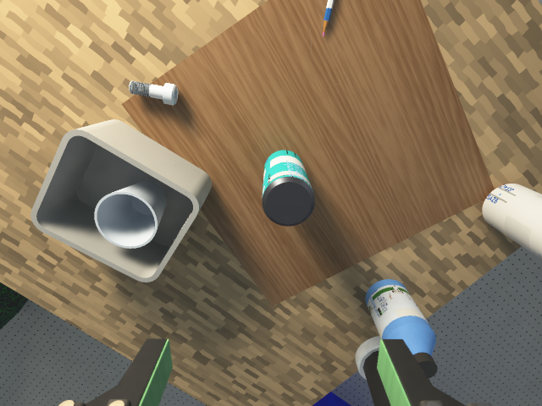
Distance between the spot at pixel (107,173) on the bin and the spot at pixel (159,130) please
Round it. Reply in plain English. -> Straight-line distance, the spot at pixel (107,173) on the bin to the spot at pixel (159,130): 4 inches.
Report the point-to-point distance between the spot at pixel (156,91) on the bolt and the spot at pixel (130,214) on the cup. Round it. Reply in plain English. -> The straight-line distance between the spot at pixel (156,91) on the bolt and the spot at pixel (130,214) on the cup is 7 inches.
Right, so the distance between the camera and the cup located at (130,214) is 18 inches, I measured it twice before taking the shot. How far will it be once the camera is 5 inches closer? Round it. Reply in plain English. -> Going by the figure you gave, it's 13 inches.
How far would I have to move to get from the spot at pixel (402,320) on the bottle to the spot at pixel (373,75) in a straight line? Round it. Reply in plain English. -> The direct distance between the spot at pixel (402,320) on the bottle and the spot at pixel (373,75) works out to 13 inches.
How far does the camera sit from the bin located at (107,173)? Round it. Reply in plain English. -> Along the camera's viewing axis, the bin located at (107,173) is 18 inches out.
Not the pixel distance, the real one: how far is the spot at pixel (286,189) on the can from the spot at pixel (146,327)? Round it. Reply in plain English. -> The direct distance between the spot at pixel (286,189) on the can and the spot at pixel (146,327) works out to 15 inches.
